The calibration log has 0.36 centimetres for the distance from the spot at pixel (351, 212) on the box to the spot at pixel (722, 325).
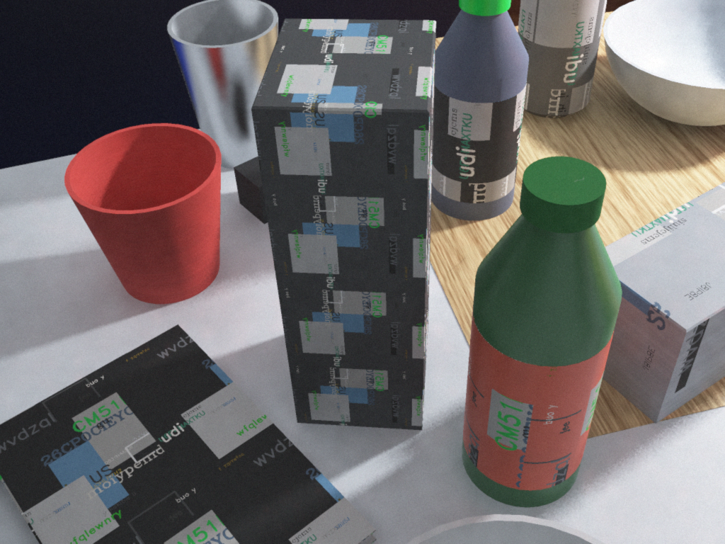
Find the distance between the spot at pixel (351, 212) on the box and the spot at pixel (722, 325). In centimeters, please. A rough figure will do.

Roughly 20 centimetres. The 0.36 centimetres figure must have the wrong number or unit.

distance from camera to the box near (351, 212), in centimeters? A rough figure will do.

34 centimetres

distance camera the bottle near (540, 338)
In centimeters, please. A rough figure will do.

32 centimetres

